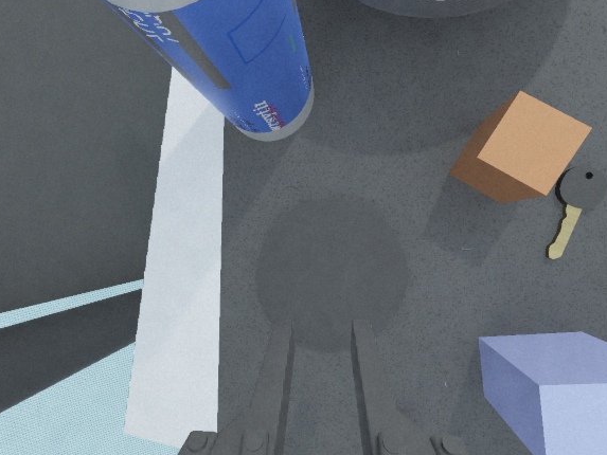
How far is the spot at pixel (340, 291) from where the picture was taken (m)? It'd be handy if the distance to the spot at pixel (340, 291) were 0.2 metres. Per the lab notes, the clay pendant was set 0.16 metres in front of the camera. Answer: Around 0.16 metres
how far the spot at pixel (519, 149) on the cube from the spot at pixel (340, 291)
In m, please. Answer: Around 0.12 metres
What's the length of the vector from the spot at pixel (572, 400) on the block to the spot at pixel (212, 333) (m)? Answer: Around 0.19 metres
